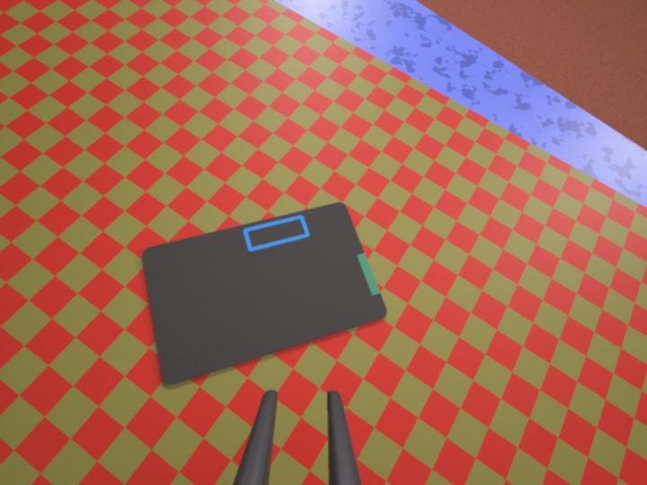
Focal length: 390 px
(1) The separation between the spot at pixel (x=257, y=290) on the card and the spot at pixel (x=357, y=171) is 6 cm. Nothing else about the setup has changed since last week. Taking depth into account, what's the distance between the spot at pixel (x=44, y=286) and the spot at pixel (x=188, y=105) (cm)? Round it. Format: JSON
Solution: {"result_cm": 8}
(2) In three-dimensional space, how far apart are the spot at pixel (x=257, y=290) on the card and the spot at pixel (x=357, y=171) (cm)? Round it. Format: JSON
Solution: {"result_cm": 6}
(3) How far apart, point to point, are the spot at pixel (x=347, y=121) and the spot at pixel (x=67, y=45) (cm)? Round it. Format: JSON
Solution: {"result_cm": 12}
